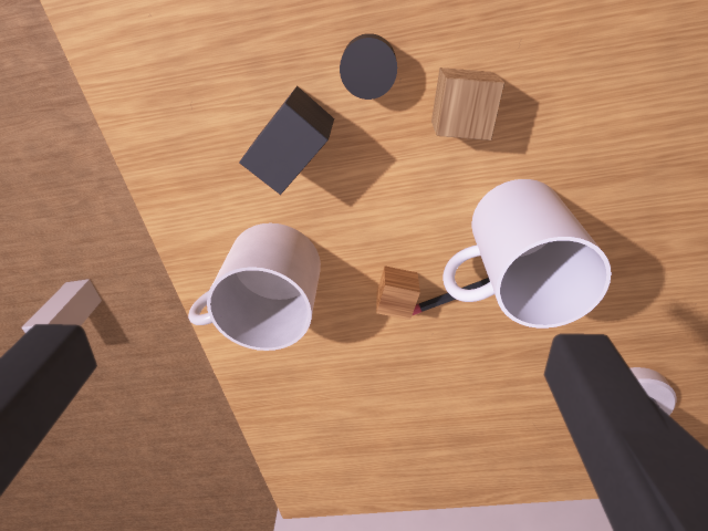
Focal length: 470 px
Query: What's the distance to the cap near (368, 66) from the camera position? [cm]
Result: around 34.1cm
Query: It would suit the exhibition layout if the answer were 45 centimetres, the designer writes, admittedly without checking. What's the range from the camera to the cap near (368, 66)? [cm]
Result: around 34.1cm
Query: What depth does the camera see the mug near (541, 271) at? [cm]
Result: around 41.6cm
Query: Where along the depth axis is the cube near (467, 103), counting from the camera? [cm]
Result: around 33.7cm
